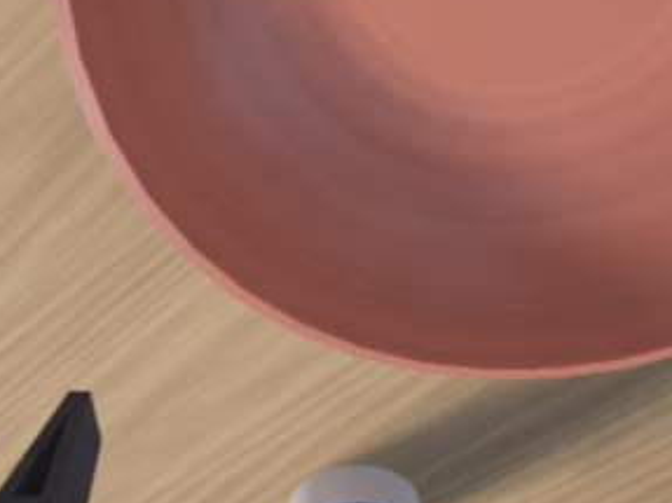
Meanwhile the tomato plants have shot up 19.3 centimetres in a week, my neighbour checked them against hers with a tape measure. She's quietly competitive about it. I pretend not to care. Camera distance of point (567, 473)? Estimated at 29.2 centimetres.
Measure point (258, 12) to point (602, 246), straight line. Looks like 9.6 centimetres.
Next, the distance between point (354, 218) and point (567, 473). They're about 14.7 centimetres apart.
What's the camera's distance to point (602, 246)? About 20.1 centimetres from the camera.
